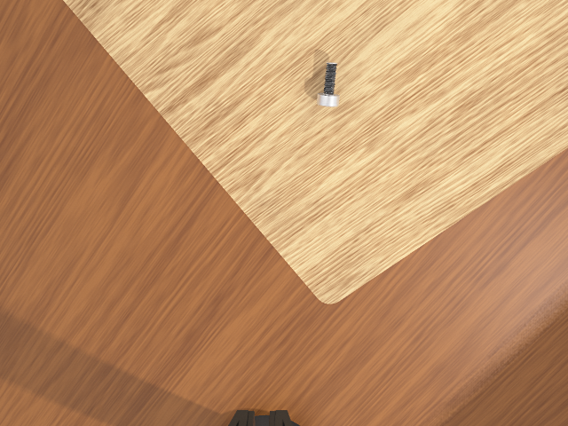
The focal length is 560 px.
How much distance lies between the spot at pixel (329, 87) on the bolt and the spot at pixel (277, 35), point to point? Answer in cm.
Roughly 5 cm
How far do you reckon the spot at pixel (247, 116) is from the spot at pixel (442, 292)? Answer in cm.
Roughly 20.5 cm
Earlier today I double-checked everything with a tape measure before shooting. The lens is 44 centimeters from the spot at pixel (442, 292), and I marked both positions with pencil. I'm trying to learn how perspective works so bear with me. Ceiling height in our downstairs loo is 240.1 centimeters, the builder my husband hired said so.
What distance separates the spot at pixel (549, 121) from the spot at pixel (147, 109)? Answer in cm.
Roughly 28.5 cm
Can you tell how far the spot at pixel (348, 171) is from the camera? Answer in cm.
Roughly 40.7 cm
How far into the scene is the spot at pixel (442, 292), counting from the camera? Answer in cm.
44 cm
